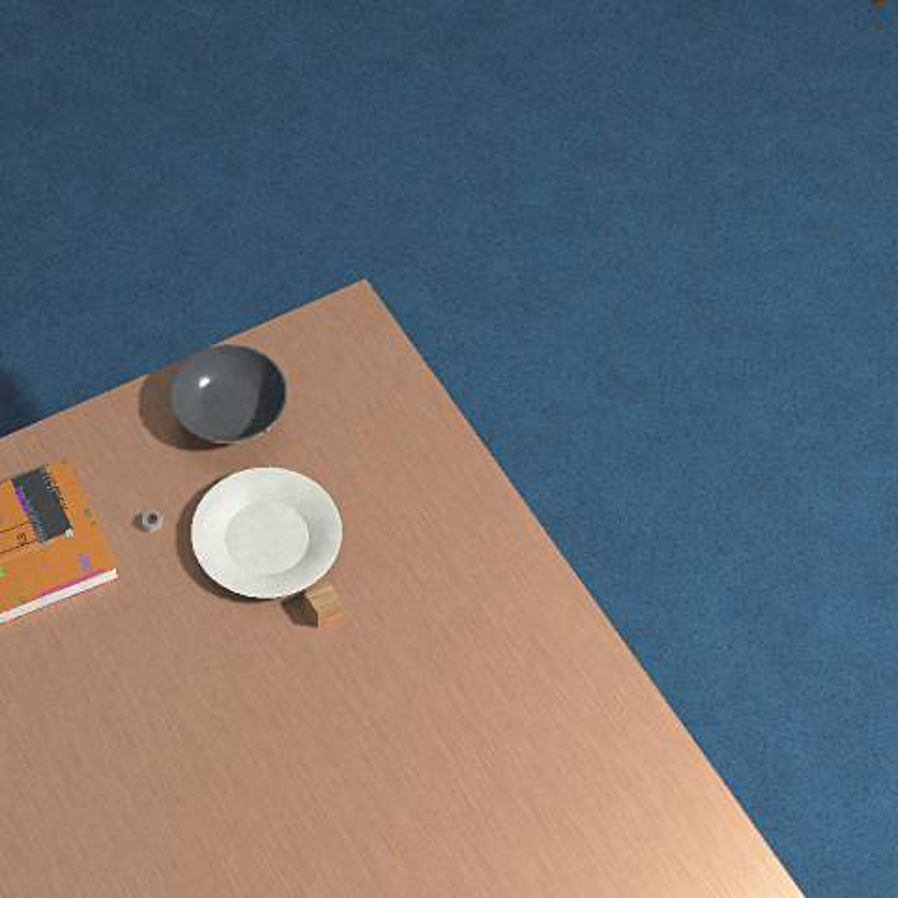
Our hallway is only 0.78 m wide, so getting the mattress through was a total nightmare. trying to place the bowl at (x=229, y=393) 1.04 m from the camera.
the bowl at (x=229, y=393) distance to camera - 2.06 m
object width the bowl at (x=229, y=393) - 0.13 m
